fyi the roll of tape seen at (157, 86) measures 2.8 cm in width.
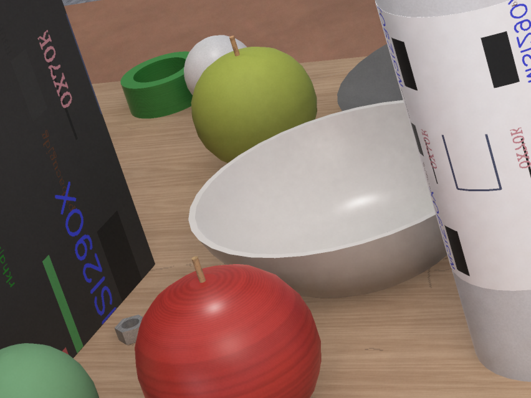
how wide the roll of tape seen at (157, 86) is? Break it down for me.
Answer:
True size ≈ 2.8 cm (given)
No estimate is needed, so the answer is 2.8 cm.
